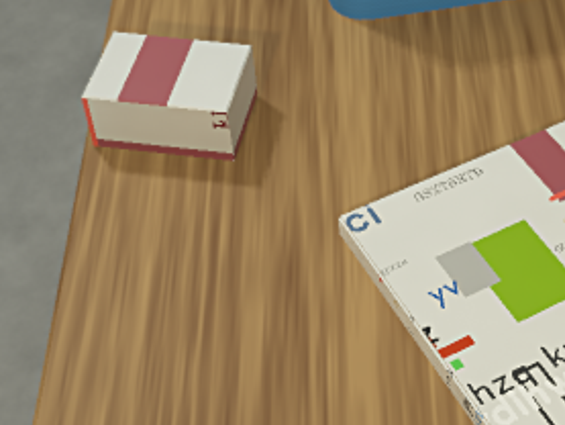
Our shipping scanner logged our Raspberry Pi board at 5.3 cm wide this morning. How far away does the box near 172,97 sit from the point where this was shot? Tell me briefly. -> The camera is 52.6 cm from the box near 172,97.
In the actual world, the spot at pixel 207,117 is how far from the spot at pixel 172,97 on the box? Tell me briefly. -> 1.7 cm
